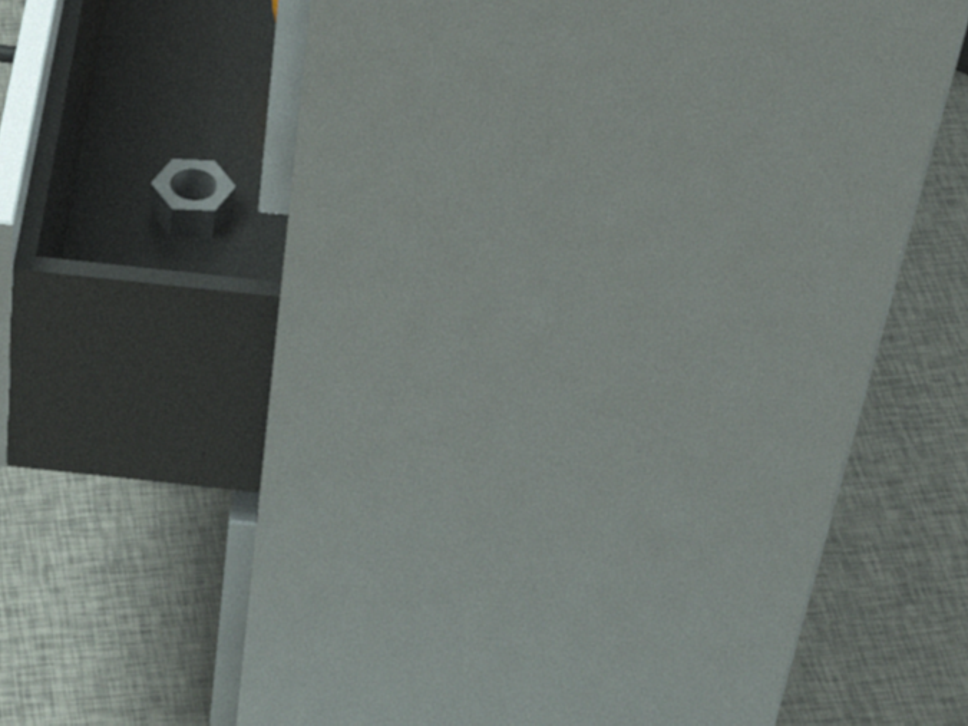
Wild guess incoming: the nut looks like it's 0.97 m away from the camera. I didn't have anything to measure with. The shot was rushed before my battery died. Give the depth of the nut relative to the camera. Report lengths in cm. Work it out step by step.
Physical size ≈ 3.6 cm
Edges: (151, 196), (233, 201)
Apparent size = sqrt((233 - 151)^2 + (201 - 196)^2) = 82 px
Focal length ≈ 3380 px
Depth = focal length * physical size / apparent size = 3380 * 3.6 / 82 = 148.4 cm
